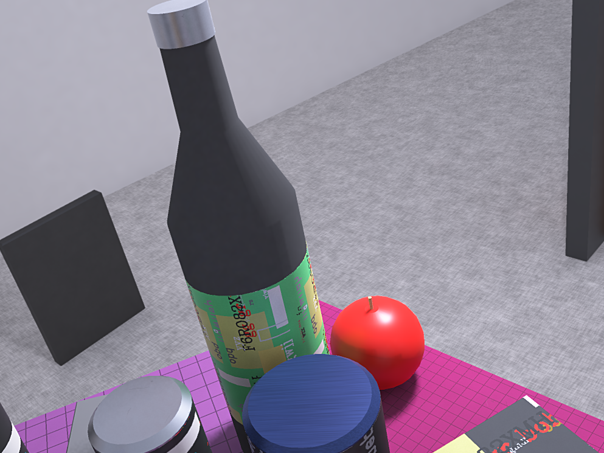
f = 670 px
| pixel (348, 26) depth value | 3532mm |
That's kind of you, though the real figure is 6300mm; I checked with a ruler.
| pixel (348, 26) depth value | 6300mm |
